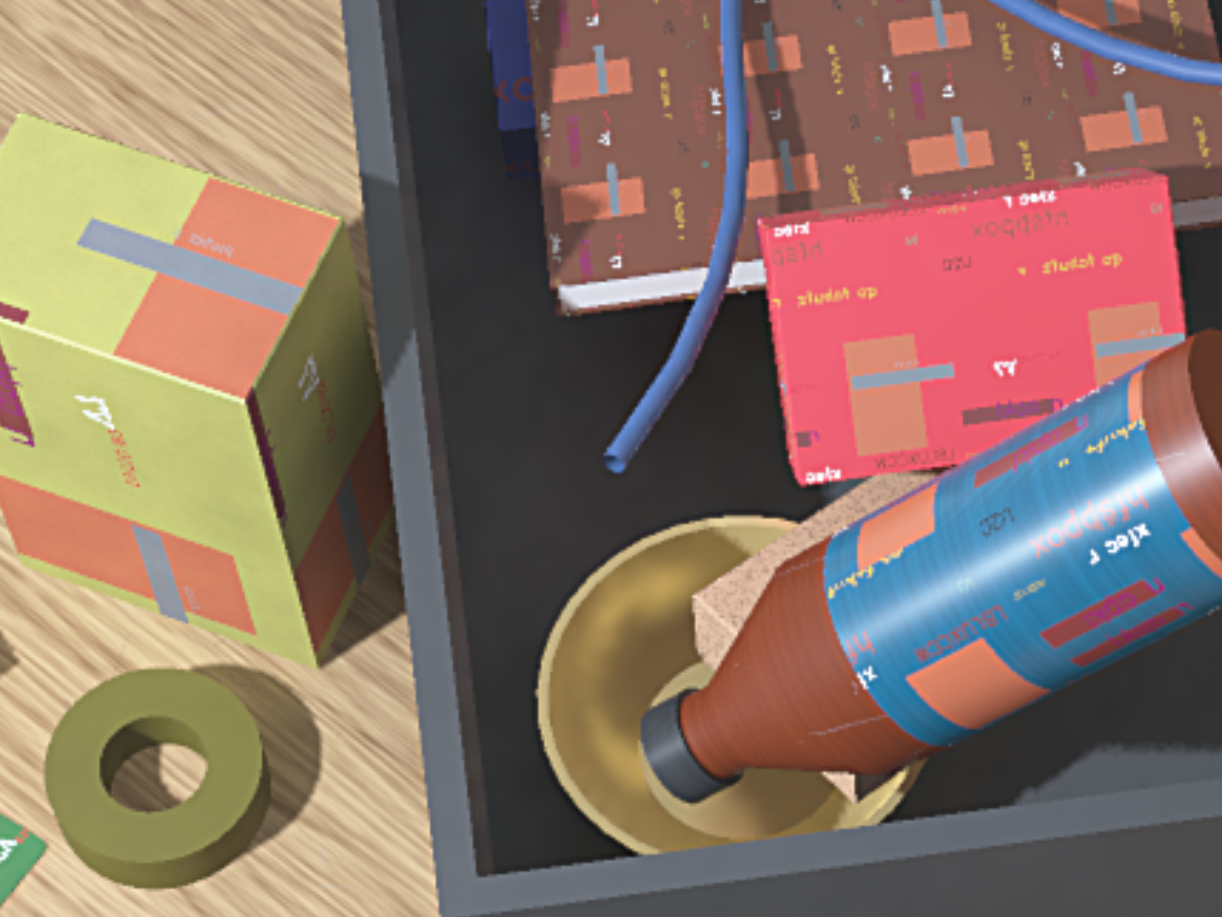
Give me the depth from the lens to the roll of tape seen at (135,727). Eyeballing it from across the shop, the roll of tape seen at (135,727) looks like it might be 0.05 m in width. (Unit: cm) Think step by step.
Physical span: about 6.4 cm
Opposite edges: (57, 821), (259, 735)
Span in the image = sqrt((259 - 57)^2 + (821 - 735)^2) = 220 px
Focal length: about 4240 px
Distance = focal length * physical span / span in the image = 4240 * 6.4 / 220 = 123.3 cm
